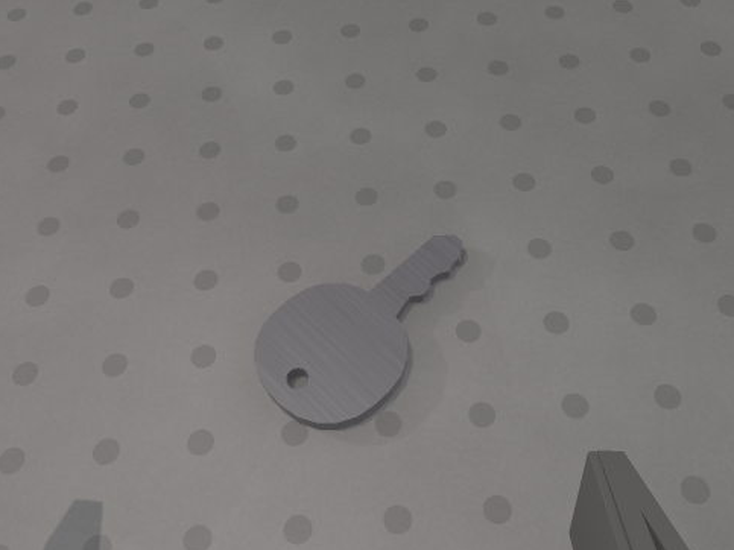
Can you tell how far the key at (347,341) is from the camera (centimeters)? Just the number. 13.2
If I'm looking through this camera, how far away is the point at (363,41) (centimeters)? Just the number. 17.6
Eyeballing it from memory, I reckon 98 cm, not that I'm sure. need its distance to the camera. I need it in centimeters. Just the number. 17.6
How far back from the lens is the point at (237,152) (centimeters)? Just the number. 16
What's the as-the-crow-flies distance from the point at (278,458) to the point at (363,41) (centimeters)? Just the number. 10.1
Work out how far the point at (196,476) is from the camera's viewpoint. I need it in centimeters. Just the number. 12.4
